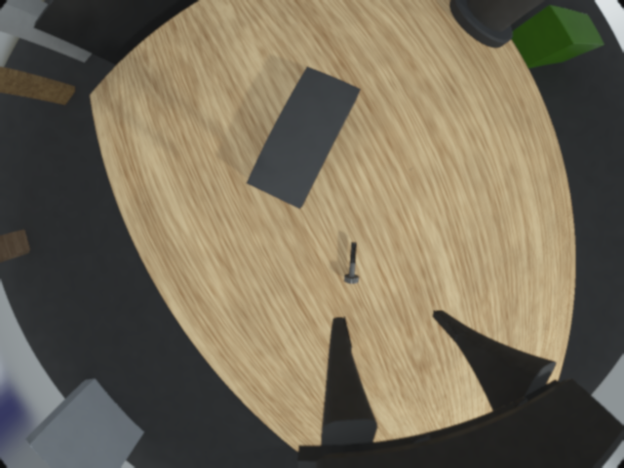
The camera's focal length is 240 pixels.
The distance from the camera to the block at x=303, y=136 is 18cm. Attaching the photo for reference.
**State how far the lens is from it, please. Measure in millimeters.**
180

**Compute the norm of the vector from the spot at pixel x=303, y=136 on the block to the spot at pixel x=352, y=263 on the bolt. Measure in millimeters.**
119

